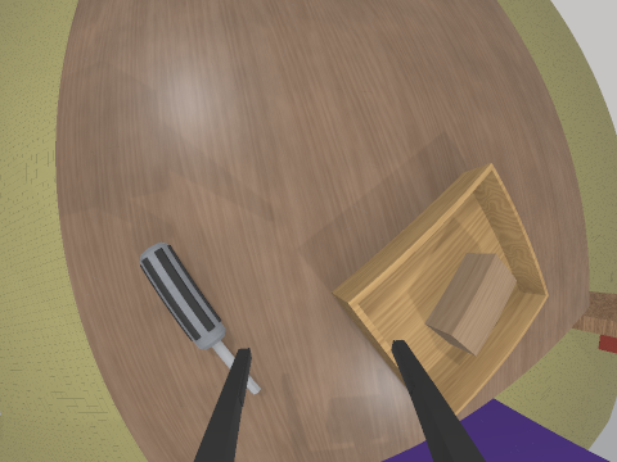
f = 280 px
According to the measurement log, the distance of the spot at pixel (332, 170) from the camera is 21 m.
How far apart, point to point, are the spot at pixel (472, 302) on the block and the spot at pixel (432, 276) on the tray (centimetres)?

around 4.5 cm

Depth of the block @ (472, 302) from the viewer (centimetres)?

around 18.5 cm

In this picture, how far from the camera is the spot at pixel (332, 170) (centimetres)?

21 m can't be right. It looks like about 21.3 cm.

